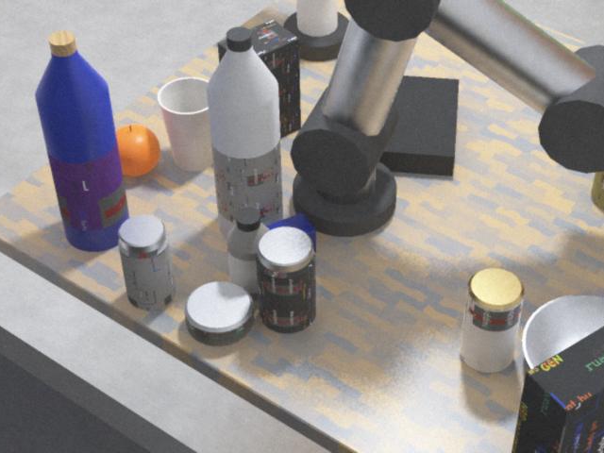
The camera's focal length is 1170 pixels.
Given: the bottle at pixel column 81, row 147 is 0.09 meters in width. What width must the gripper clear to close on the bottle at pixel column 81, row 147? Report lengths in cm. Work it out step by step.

Real size ≈ 9.0 cm (given)
No estimate is needed, so the answer is 9.0 cm.
